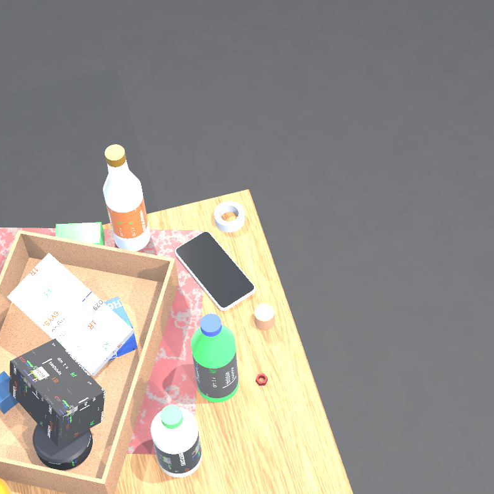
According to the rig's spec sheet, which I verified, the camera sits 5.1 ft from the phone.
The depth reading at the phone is 5.1 ft.
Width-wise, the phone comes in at 0.2 ft.
